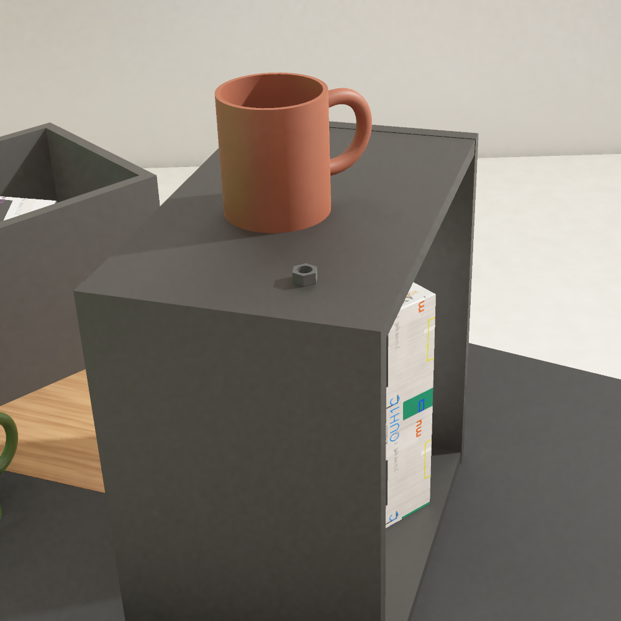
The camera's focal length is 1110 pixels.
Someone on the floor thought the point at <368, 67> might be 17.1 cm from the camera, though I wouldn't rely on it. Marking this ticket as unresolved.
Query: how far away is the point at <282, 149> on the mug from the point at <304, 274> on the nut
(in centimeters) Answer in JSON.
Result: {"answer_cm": 8.2}
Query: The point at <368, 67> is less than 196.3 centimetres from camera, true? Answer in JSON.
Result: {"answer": false}
